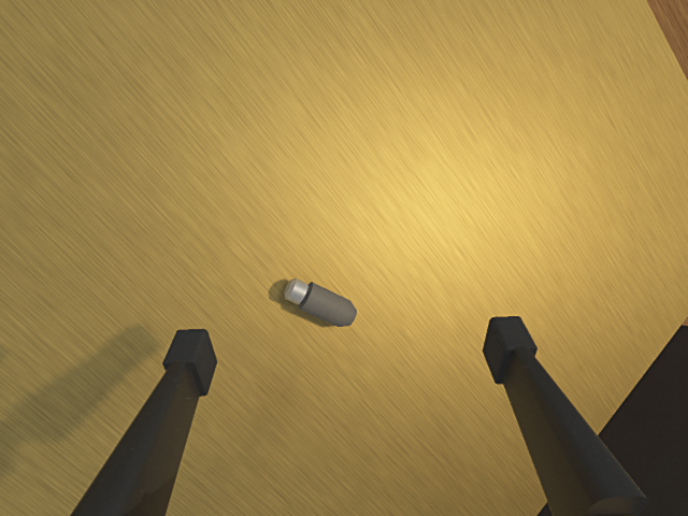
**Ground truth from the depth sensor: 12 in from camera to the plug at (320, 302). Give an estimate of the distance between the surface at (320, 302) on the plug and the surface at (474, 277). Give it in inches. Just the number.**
6

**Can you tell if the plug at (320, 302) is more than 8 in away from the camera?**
Yes

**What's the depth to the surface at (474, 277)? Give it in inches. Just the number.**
15

